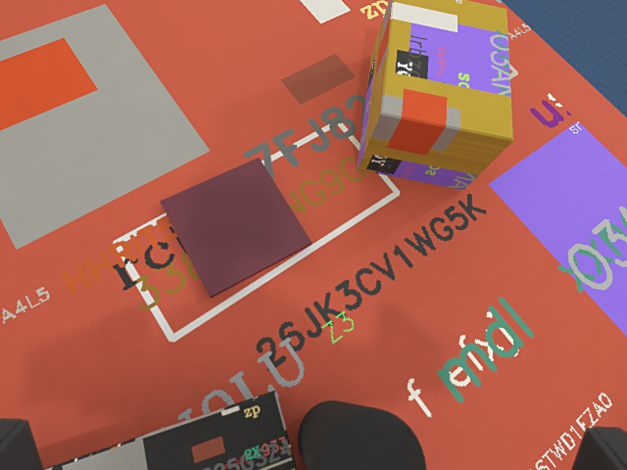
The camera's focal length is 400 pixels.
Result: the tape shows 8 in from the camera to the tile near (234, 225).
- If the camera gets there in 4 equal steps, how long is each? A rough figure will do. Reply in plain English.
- It works out to 2 in.
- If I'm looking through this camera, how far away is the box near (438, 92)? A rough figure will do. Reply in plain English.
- The distance between the lens and the box near (438, 92) is 7 in.
